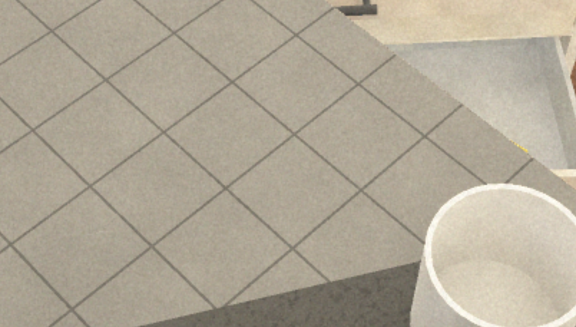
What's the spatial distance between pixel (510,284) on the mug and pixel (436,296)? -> 96 mm
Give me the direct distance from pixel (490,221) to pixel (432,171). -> 81 mm
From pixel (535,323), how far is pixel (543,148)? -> 989 mm
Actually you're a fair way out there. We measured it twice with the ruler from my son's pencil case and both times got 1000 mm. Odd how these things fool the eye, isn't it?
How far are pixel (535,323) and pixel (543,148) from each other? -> 1000 mm
